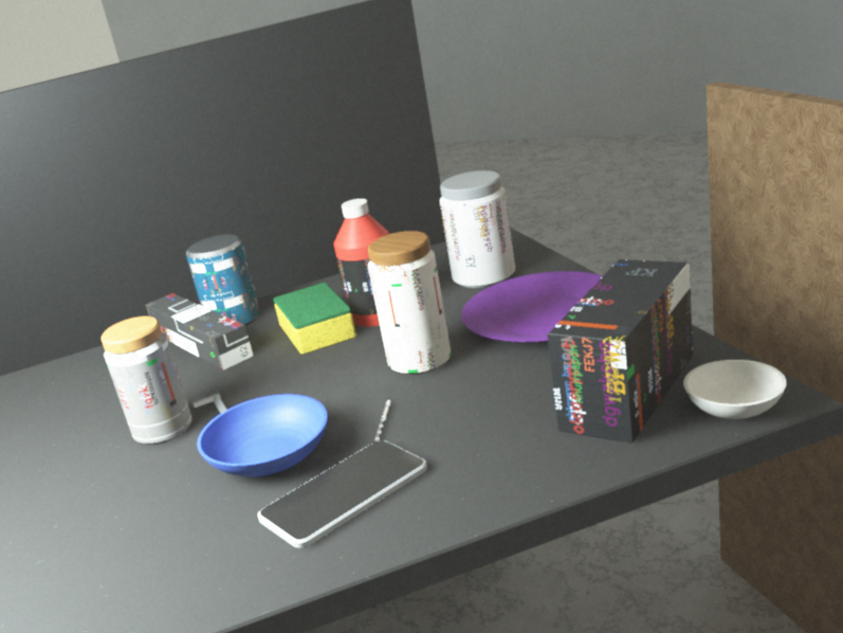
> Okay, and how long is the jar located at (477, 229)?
5.6 inches
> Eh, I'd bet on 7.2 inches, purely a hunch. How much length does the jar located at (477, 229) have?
5.6 inches
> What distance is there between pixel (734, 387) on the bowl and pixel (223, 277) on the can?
24.5 inches
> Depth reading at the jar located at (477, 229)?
44.3 inches
